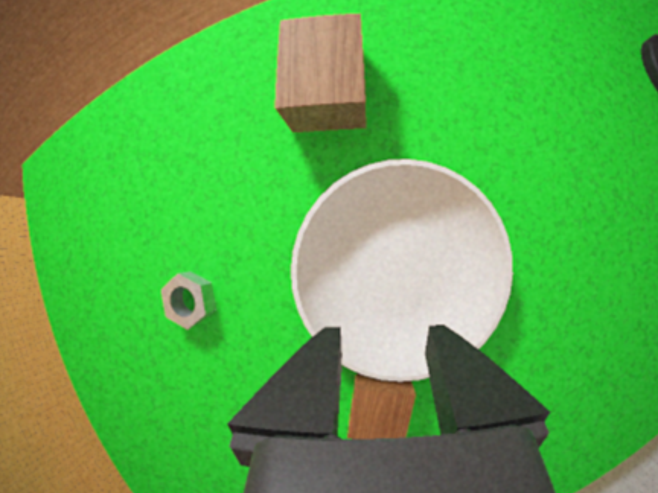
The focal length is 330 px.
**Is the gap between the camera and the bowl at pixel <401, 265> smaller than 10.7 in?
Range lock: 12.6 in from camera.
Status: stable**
no

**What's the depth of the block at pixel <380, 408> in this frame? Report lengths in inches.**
10.6

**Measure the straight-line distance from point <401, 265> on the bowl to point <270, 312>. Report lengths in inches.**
5.7

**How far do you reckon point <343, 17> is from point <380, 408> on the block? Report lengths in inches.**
14.3

